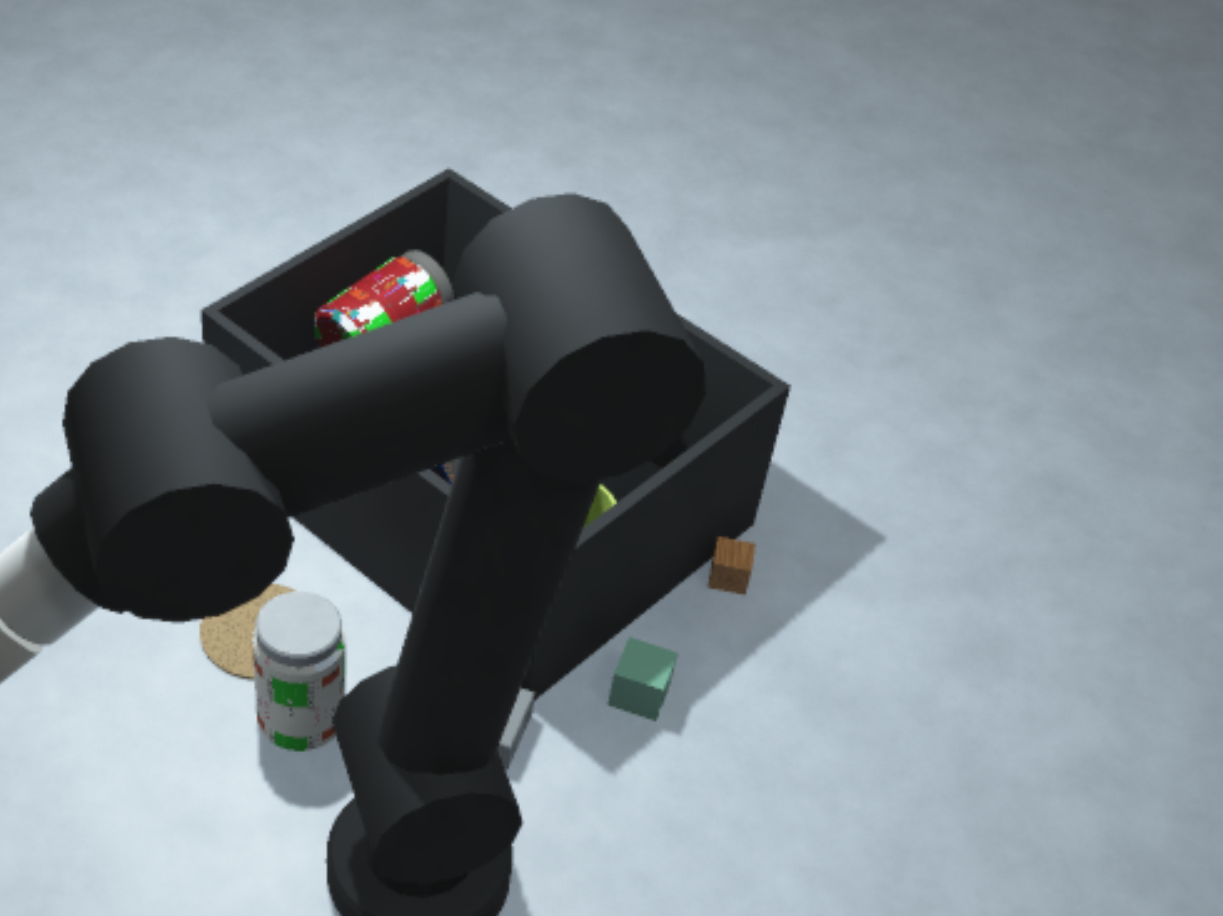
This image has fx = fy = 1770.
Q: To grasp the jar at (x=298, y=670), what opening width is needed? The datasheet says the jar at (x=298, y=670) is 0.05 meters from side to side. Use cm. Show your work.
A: Physical size ≈ 5.0 cm (your figure)
Answer: 5.0 cm
